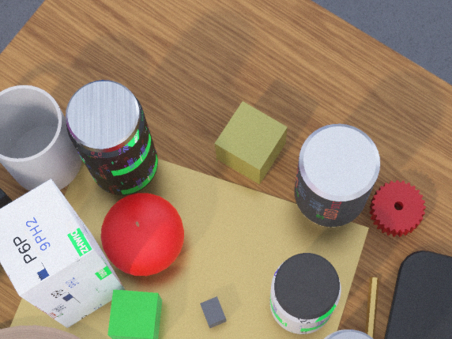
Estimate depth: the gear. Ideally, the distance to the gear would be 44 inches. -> 36.9 inches
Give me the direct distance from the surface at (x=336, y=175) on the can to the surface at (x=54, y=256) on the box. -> 10.4 inches
